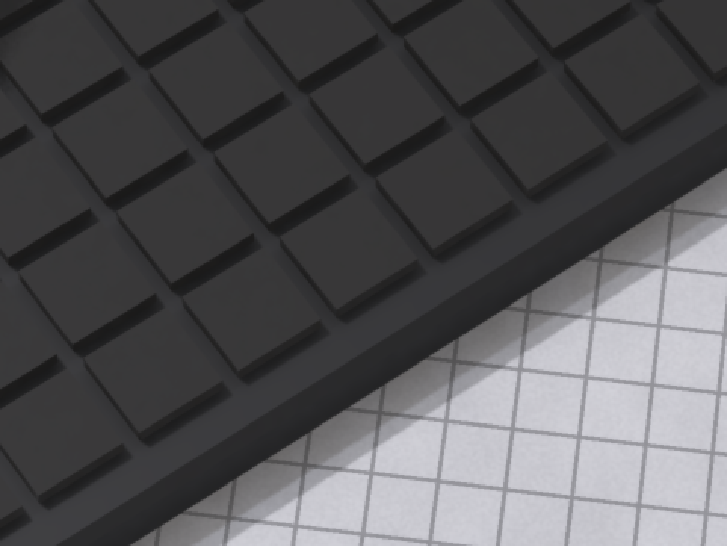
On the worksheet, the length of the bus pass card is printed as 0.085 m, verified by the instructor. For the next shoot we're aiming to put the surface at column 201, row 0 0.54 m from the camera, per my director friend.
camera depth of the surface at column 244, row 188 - 0.695 m
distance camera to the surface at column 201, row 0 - 0.711 m
